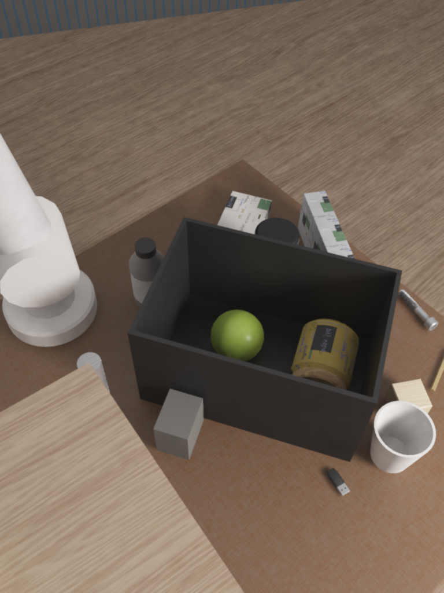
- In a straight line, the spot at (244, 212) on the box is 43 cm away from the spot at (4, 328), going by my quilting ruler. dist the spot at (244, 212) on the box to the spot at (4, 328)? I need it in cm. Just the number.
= 43
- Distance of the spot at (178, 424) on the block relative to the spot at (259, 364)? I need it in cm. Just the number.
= 17.8
